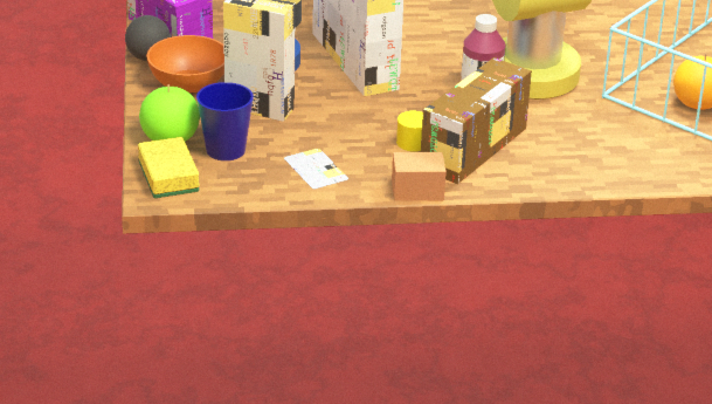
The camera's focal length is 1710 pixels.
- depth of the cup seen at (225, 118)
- Roughly 2.26 meters
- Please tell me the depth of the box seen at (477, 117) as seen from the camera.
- Roughly 2.25 meters
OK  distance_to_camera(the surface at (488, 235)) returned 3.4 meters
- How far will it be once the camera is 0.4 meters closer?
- 3 meters
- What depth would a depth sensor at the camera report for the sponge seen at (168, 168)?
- Roughly 2.06 meters
